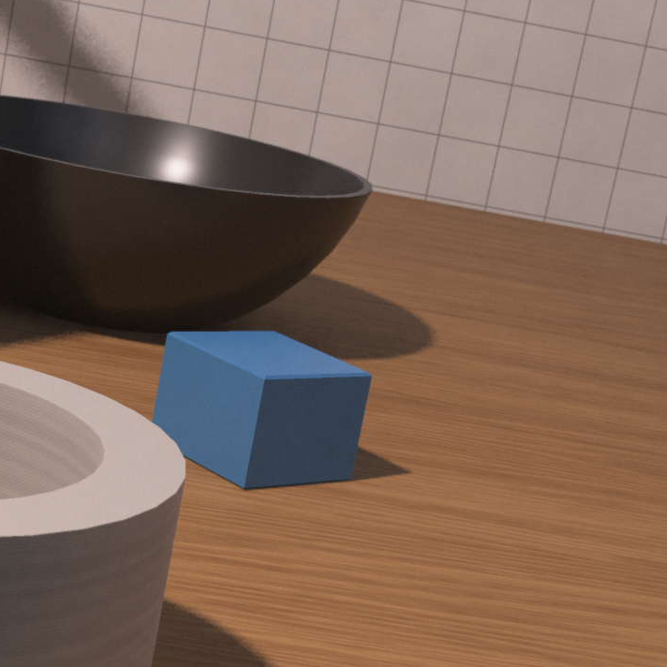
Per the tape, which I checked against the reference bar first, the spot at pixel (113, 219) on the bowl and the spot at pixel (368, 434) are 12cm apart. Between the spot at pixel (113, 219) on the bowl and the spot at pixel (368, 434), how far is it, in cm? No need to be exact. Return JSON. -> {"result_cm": 12}
